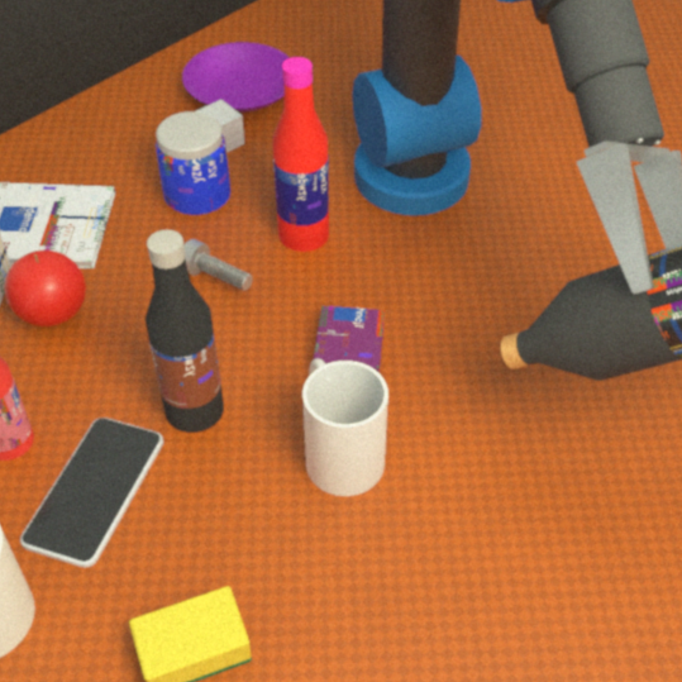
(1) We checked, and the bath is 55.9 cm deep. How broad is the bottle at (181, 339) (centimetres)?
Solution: 5.7 cm.
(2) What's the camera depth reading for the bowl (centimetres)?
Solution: 143.6 cm.
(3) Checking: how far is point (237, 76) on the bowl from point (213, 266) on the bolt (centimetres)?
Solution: 39.6 cm.
